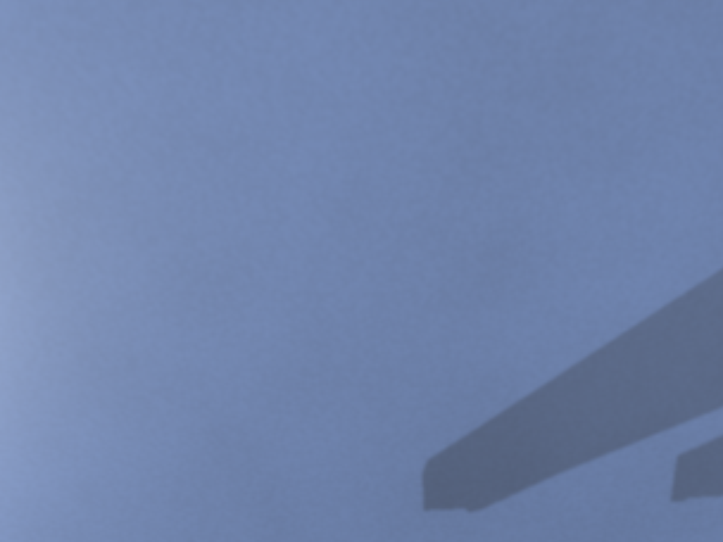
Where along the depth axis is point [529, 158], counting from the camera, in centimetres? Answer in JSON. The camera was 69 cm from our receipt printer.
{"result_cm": 9.5}
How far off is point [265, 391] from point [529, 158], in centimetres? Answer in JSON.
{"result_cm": 3.9}
